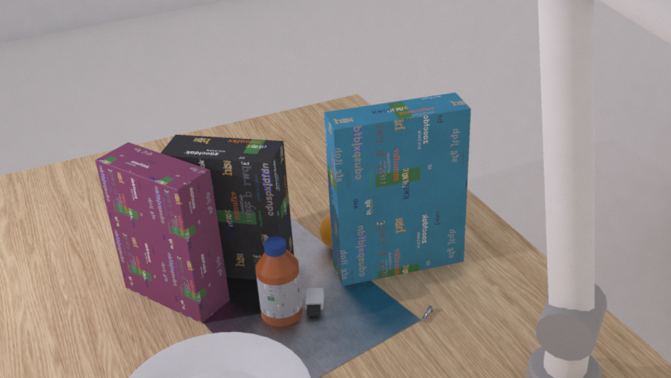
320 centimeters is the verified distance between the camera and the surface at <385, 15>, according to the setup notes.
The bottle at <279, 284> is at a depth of 83 centimeters.
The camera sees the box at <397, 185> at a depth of 86 centimeters.
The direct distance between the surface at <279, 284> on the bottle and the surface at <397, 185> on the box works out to 17 centimeters.
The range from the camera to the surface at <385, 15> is 320 centimeters.
